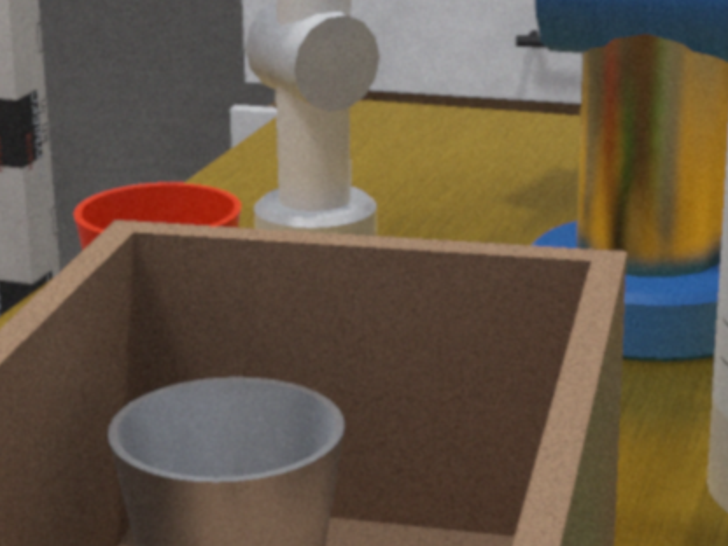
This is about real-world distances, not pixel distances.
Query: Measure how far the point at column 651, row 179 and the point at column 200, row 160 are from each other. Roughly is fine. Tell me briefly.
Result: Roughly 264 cm.
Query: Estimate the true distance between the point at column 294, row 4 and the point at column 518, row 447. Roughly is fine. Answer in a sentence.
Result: The distance is about 34 cm.
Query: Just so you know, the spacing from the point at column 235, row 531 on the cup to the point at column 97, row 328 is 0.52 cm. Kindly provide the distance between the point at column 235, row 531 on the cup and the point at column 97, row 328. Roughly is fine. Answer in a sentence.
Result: About 11 cm, going by the photo. Is 0.52 cm a typo?
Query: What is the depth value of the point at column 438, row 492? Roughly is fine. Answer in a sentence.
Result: That's 68 cm.
